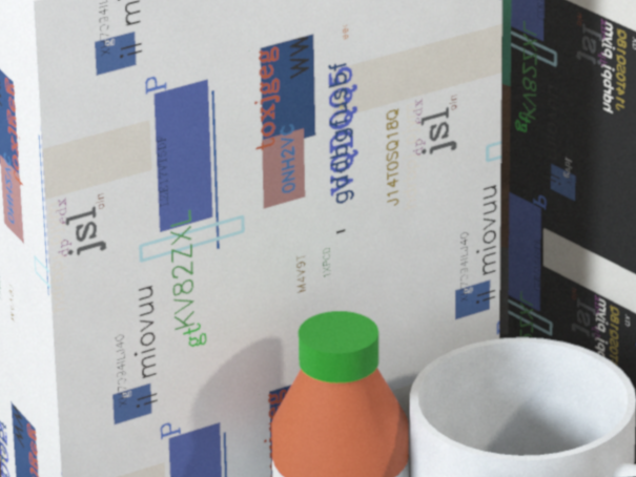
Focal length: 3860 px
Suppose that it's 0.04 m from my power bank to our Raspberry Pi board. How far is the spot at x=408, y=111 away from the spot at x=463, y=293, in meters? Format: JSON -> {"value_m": 0.09}
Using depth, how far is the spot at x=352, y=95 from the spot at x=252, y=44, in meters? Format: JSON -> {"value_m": 0.05}
